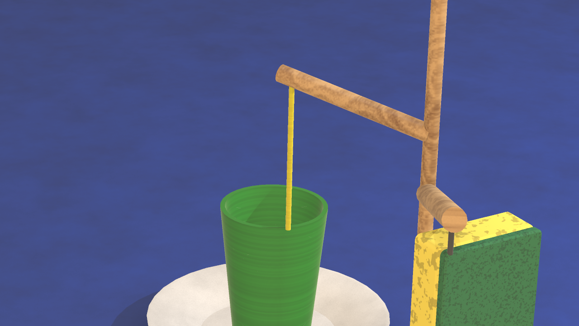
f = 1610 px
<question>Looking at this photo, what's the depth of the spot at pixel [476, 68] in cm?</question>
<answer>roughly 186.6 centimetres</answer>
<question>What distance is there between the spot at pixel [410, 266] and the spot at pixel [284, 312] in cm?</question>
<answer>roughly 37.9 centimetres</answer>
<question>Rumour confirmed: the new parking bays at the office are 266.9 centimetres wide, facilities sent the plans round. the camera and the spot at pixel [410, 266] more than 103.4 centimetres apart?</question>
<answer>yes</answer>
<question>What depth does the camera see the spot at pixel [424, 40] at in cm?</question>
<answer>roughly 195.8 centimetres</answer>
